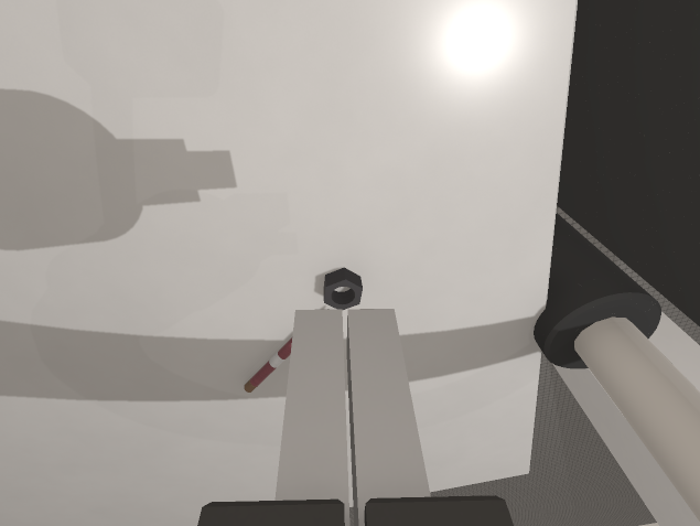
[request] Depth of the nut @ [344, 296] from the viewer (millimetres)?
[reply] I'd say 257 millimetres.
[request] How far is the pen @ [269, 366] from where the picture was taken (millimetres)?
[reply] Its depth is about 294 millimetres.
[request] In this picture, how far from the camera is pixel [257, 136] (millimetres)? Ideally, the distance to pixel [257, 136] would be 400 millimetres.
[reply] 188 millimetres or so.
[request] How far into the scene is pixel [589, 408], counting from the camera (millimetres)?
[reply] Its depth is about 1388 millimetres.
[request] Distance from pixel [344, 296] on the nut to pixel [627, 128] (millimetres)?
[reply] Around 676 millimetres, point to point.
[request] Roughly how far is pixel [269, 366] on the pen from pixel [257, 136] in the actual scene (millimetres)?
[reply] Roughly 188 millimetres in a straight line.
